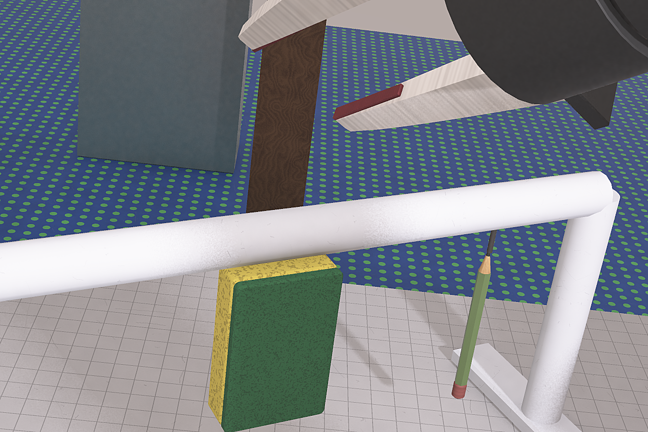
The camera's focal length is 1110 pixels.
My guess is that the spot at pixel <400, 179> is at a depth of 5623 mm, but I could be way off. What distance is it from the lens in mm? 3268
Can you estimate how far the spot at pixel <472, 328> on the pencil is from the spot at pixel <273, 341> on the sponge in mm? 145
